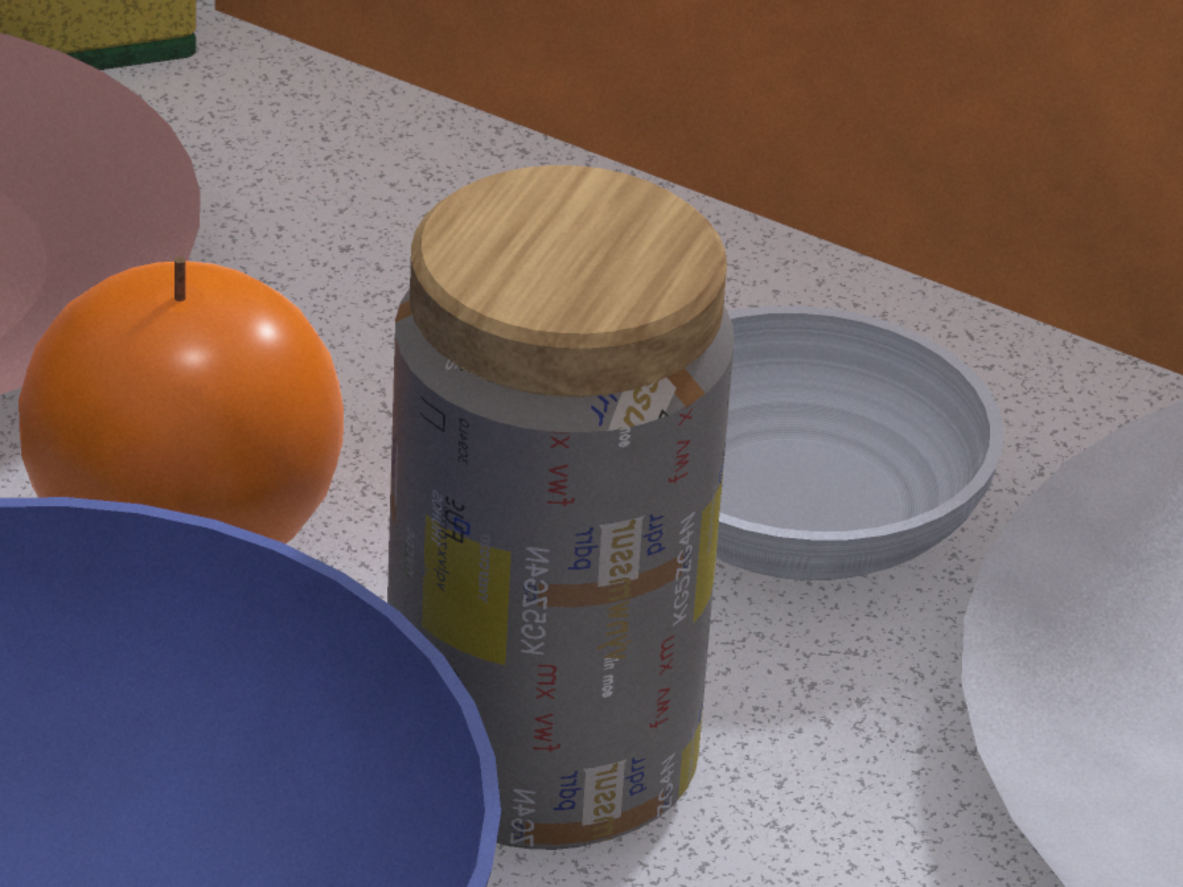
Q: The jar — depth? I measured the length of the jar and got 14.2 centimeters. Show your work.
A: Physical size = 14.2 cm (your figure)
Opposite edges: (540, 849), (572, 165)
Size in pixels = sqrt((572 - 540)**2 + (849 - 165)**2) = 685 px
Focal length ~ 4440 px
Distance from the camera = focal length * physical size / size in pixels = 4440 * 14.2 / 685 = 92.0 cm
